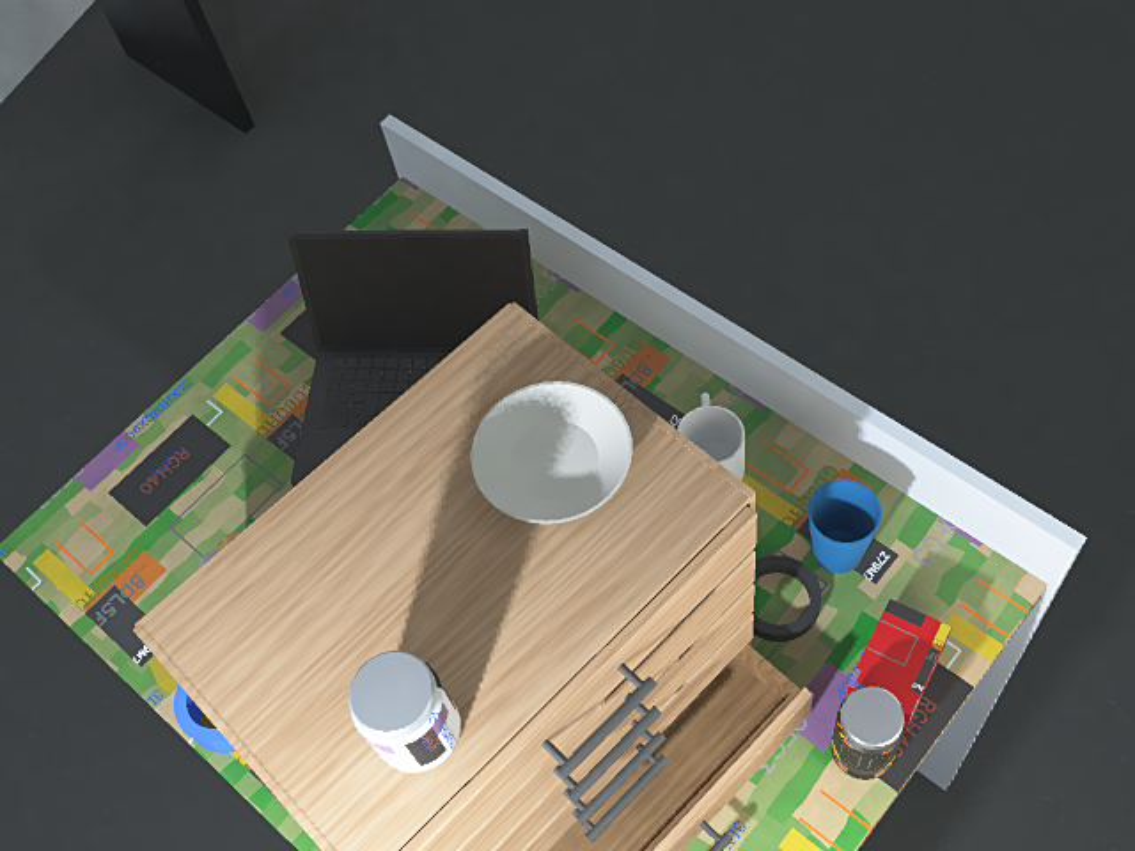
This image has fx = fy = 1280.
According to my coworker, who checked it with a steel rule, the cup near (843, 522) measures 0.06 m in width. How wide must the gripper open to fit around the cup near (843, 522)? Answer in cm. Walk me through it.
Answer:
Real span ≈ 6.0 cm (as stated)
There's nothing to calculate: the width is 6.0 cm.
